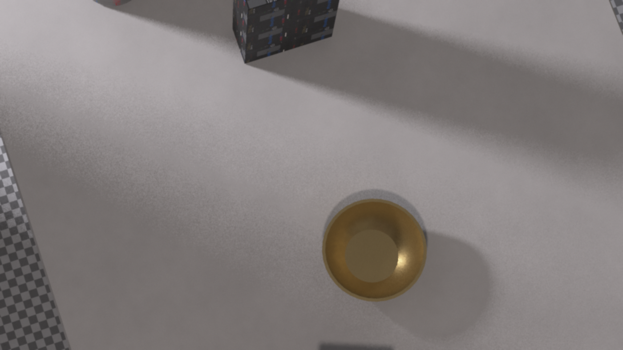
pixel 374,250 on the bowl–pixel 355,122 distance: 0.13 meters
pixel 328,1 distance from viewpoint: 1.69 meters
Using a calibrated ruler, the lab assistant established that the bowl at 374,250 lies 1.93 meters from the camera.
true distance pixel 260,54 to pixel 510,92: 0.27 meters
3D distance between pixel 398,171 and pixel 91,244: 0.33 meters
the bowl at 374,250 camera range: 1.93 meters
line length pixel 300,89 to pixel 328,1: 0.15 meters
